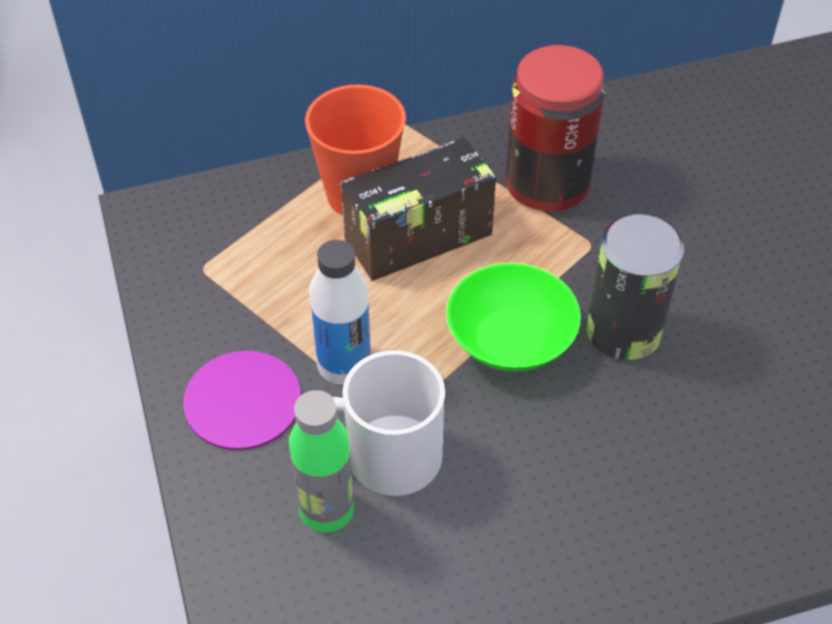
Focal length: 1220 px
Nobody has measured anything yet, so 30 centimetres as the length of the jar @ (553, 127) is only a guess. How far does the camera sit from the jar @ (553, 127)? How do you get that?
True size: about 15.5 cm
Edges: (548, 210), (562, 46)
Apparent size = sqrt((562 - 548)^2 + (210 - 46)^2) = 165 px
Depth = focal length * true size / apparent size = 1220 * 15.5 / 165 = 114.6 cm
